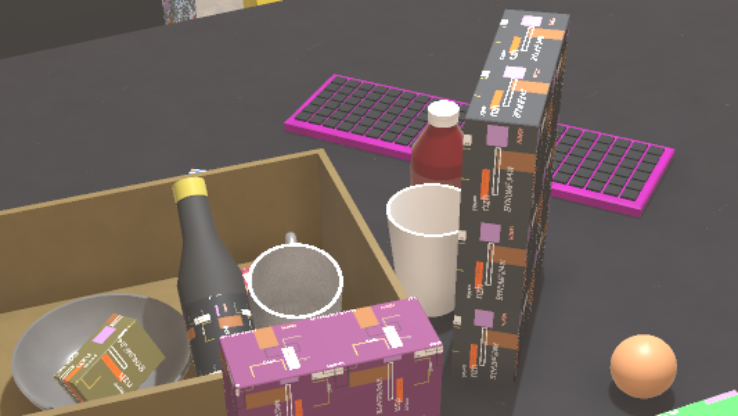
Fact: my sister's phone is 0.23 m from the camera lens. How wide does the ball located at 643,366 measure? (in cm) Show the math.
Distance from the camera ≈ 106.7 cm
Edge pixels: (611, 366), (676, 366)
Apparent size = 676 - 611 = 65 px
Focal length ≈ 1220 px
True size = distance from the camera × apparent size / focal length = 106.7 × 65 / 1220 = 5.7 cm
